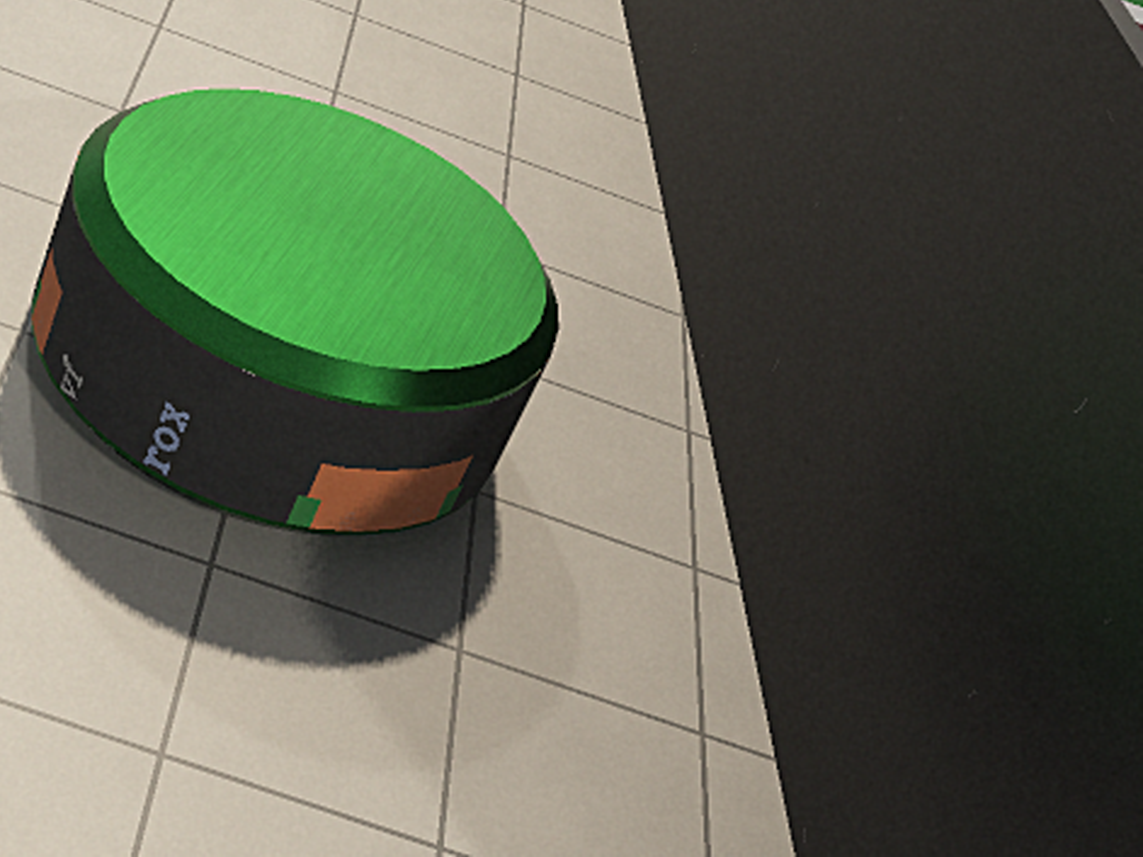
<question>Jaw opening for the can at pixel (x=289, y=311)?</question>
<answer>8.1 centimeters</answer>
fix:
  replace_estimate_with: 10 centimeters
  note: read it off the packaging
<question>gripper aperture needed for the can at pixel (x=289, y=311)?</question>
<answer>10 centimeters</answer>
